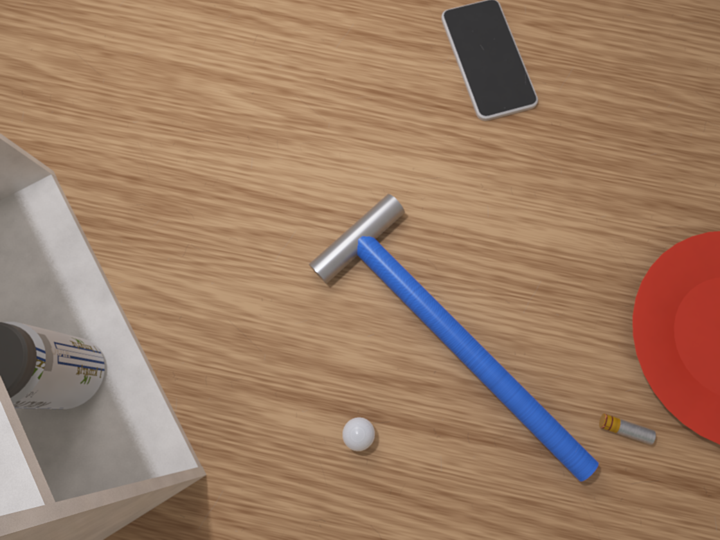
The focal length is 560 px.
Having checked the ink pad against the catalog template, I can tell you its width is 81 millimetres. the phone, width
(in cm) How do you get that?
Depth ≈ 64.2 cm
Opposite edges: (460, 69), (517, 48)
Size in pixels = √((517 − 460)² + (69 − 48)²) = 61 px
Physical size = depth × size in pixels ÷ focal length = 64.2 × 61 ÷ 560 = 7.0 cm
